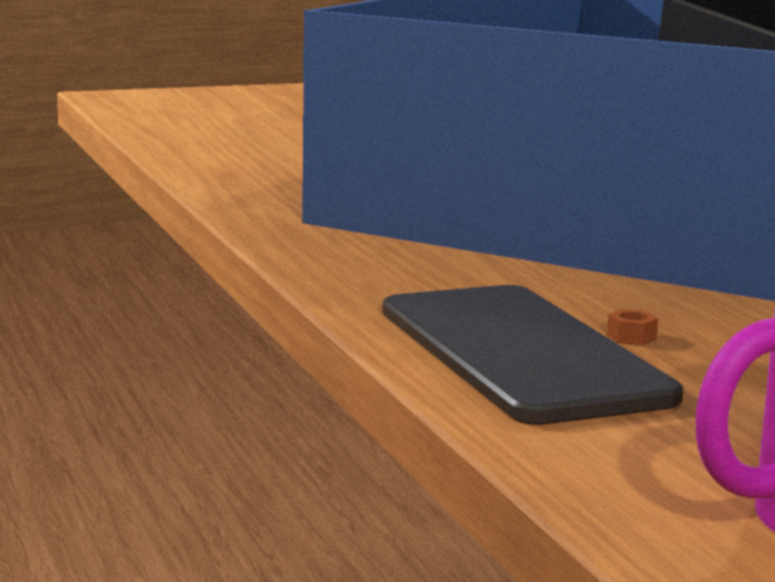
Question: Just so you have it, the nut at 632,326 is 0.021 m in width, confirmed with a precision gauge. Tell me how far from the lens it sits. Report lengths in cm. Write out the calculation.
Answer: Physical size = 2.1 cm (your figure)
Edges: (608, 325), (657, 329)
Size in the image = √((657 - 608)² + (329 - 325)²) = 49 px
Focal length ≈ 1530 px
Depth = focal length × physical size / size in the image = 1530 × 2.1 / 49 = 65.6 cm
